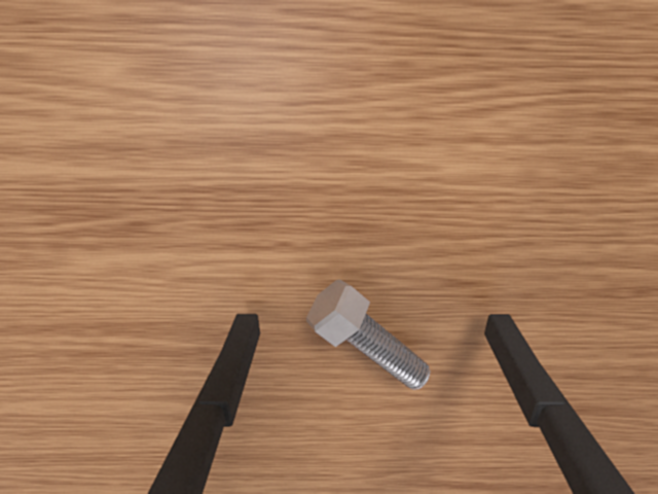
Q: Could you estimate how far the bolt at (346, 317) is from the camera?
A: 117 mm
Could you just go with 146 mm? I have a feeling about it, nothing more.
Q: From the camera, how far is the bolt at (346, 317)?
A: 117 mm
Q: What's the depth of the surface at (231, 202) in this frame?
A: 119 mm
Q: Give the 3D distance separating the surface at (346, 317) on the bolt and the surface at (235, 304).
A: 46 mm
